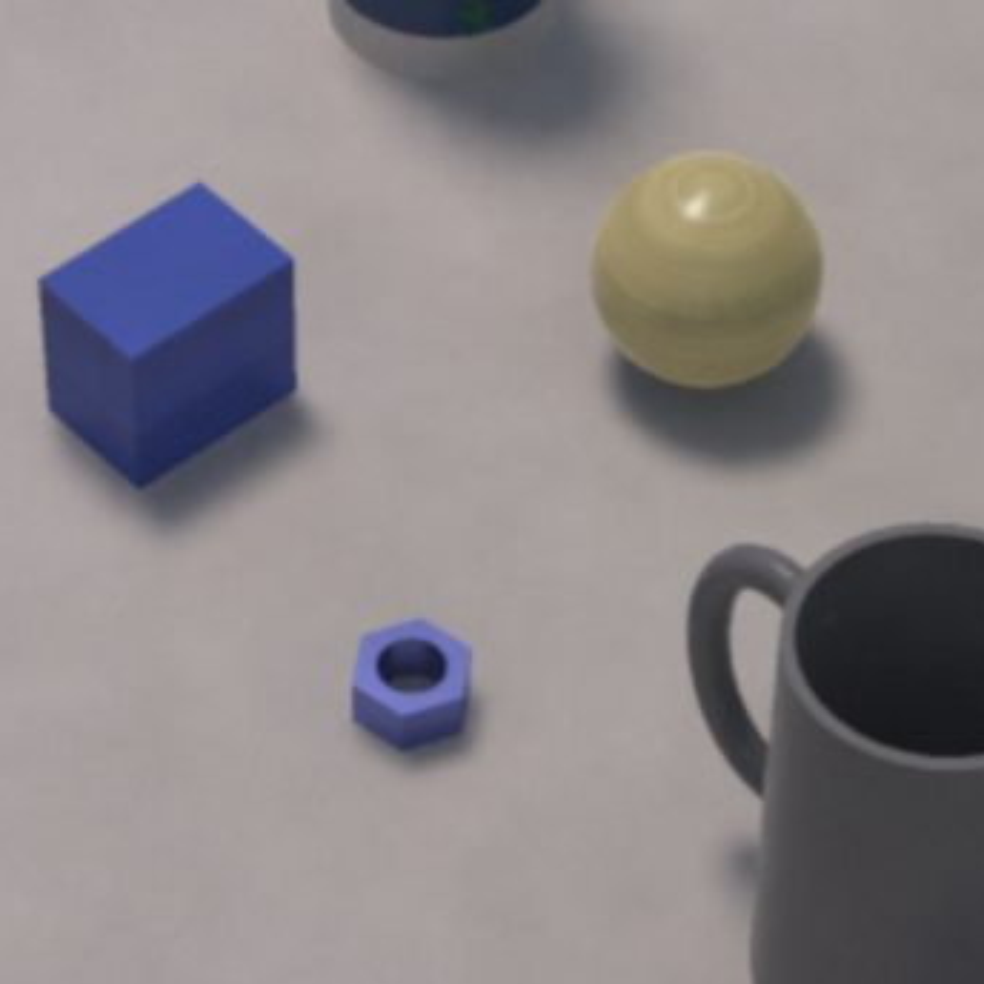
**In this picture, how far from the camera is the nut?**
about 44.2 inches

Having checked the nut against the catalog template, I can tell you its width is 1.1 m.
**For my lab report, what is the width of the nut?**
1.1 m can't be right. It looks like about 1.1 inches.

